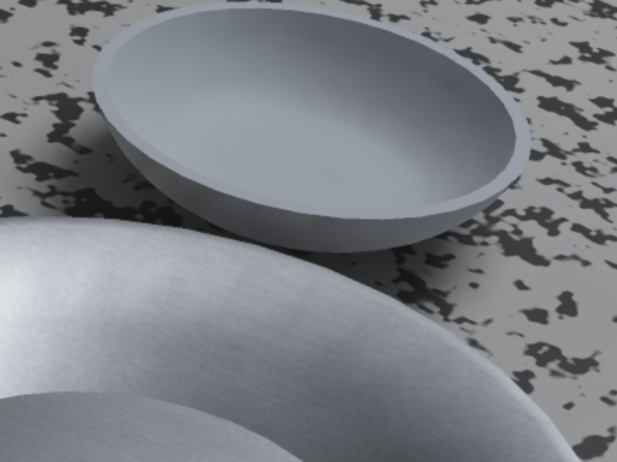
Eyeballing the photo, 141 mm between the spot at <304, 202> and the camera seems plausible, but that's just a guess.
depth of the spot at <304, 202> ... 413 mm
